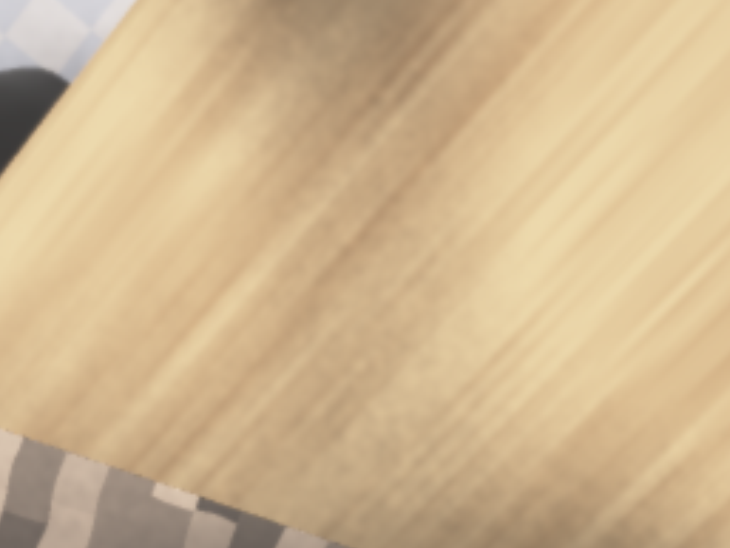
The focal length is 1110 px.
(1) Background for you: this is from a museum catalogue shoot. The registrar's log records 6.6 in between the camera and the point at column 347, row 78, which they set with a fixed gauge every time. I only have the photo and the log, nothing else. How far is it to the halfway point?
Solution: That would be 3.3 in.
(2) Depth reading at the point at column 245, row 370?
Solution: The depth is 7 in.
